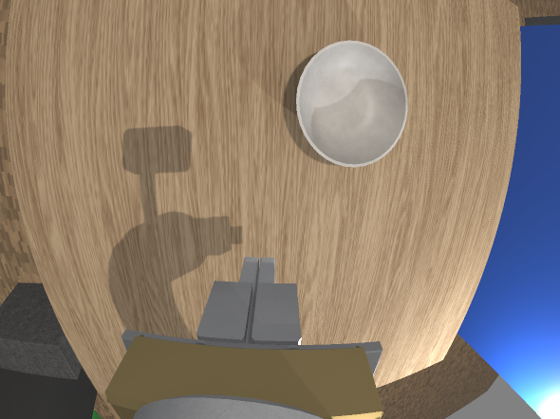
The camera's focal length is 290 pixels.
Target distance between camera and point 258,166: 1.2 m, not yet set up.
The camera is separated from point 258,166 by 0.29 m.
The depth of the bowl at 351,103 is 0.29 m.
